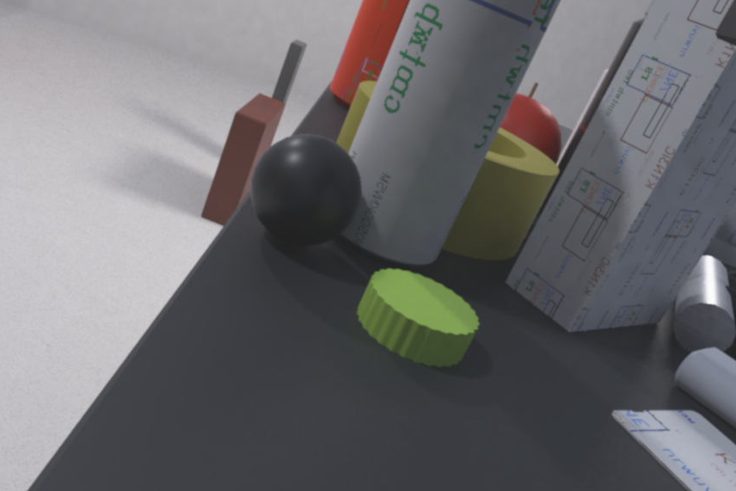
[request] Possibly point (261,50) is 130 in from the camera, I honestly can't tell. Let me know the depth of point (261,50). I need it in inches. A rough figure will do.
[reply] 144 in.
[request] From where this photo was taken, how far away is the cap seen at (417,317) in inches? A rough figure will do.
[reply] 9 in.
